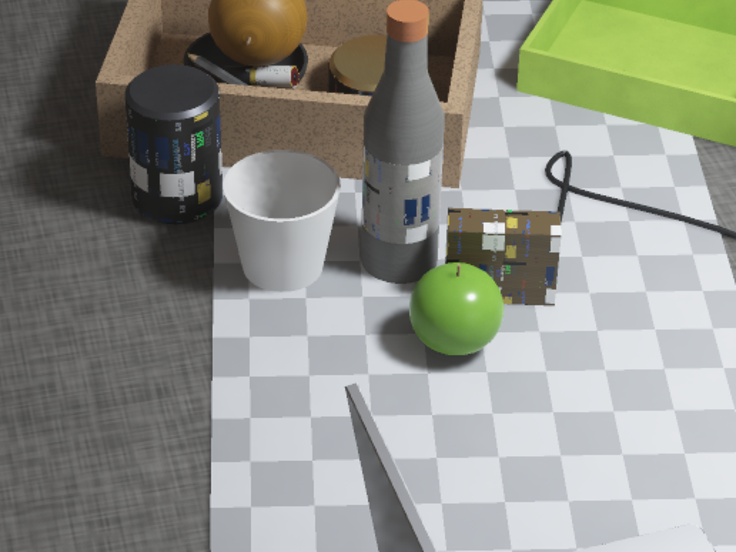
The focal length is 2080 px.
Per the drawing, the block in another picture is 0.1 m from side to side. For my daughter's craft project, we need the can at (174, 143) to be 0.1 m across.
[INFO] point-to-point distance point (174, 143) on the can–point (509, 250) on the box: 0.27 m
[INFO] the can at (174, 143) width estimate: 0.07 m
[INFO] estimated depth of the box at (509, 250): 1.55 m
